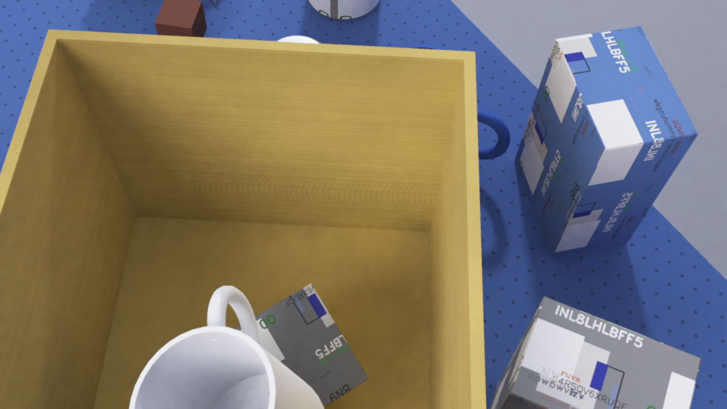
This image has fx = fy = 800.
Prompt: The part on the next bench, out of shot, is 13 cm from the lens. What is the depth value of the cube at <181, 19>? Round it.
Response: approx. 74 cm

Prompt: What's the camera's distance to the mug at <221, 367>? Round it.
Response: approx. 47 cm

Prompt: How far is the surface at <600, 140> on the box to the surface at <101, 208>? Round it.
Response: approx. 35 cm

